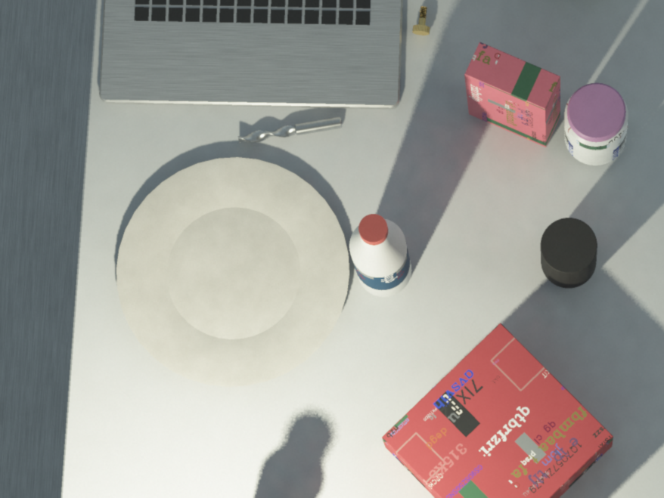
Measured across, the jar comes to 0.07 m.
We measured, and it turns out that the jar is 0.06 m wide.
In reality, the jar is 0.06 m wide.
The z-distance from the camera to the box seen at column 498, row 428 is 3.16 m.
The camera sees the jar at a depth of 3.18 m.
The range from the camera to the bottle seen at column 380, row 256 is 3.12 m.
